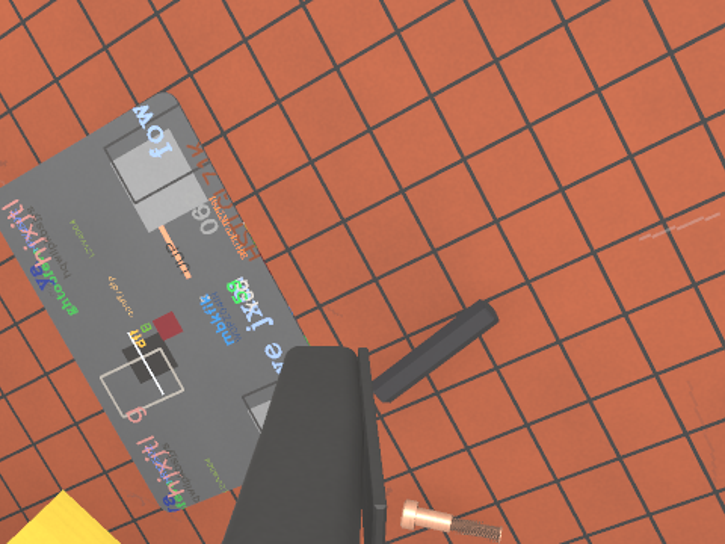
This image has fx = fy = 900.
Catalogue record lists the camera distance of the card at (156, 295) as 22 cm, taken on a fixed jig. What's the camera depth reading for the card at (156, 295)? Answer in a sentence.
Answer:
The card at (156, 295) has a depth from the camera of 22 cm.
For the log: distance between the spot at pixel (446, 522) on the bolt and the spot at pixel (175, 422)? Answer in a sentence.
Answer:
The segment joining the spot at pixel (446, 522) on the bolt and the spot at pixel (175, 422) has a length of 7.2 cm.
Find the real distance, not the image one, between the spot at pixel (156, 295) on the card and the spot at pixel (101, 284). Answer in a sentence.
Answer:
A string stretched from the spot at pixel (156, 295) on the card to the spot at pixel (101, 284) would measure 1.5 cm.
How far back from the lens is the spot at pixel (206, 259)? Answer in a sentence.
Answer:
The distance between the lens and the spot at pixel (206, 259) is 21.5 cm.
